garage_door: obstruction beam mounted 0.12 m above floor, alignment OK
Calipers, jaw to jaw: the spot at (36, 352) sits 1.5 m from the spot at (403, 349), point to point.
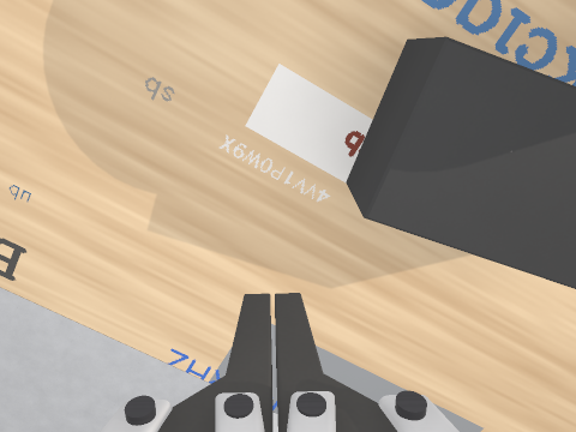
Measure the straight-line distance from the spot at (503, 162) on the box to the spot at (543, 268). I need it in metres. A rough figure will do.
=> 0.04 m
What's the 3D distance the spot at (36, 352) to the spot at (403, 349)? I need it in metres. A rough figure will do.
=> 1.5 m
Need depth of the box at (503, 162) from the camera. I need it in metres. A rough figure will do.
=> 0.14 m
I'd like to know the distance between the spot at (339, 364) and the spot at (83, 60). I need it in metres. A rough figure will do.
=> 0.18 m
